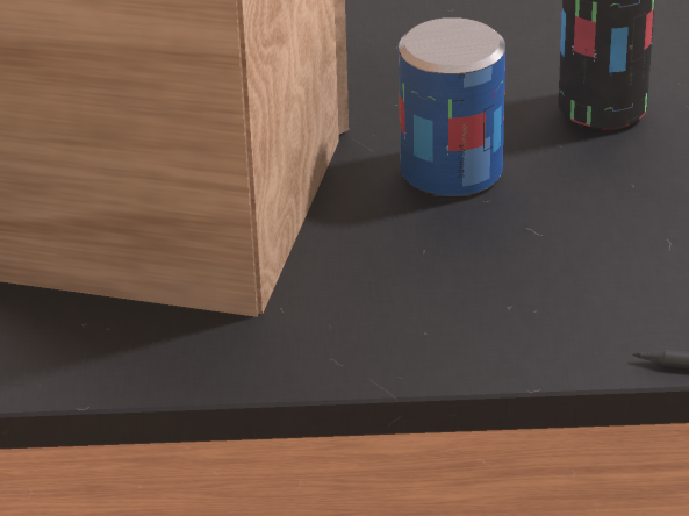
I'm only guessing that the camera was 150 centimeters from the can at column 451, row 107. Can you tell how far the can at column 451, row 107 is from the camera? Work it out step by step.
Actual size ≈ 12.6 cm
Edge pixels: (451, 18), (451, 196)
Size in pixels = 196 − 18 = 178 px
Focal length ≈ 1840 px
Distance = focal length × actual size ÷ size in pixels = 1840 × 12.6 ÷ 178 = 130.2 cm
